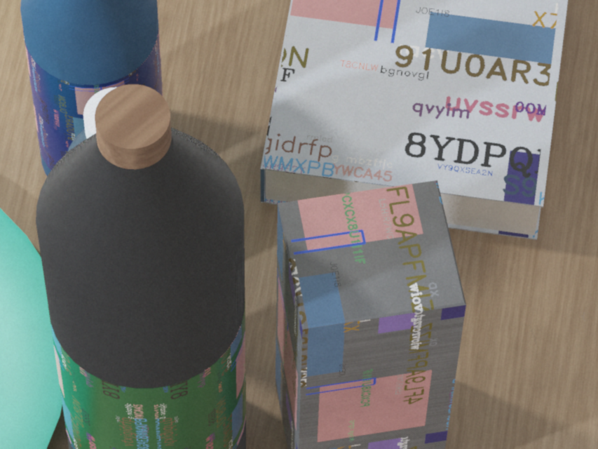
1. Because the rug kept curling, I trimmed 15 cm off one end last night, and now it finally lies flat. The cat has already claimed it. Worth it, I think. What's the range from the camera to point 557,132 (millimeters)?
Looks like 1419 millimeters.
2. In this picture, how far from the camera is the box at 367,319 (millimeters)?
1156 millimeters from the camera.
